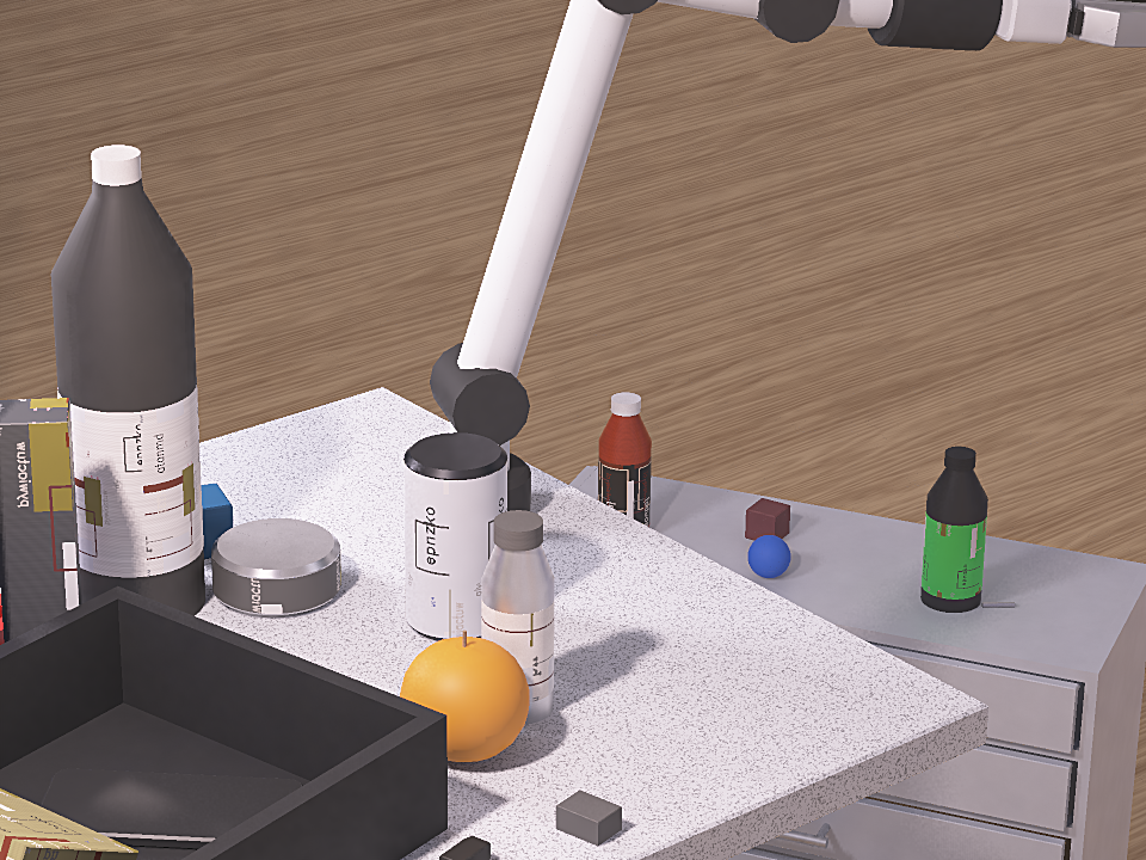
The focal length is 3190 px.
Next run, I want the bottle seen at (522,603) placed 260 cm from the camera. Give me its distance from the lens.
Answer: It's roughly 192 cm from the lens.
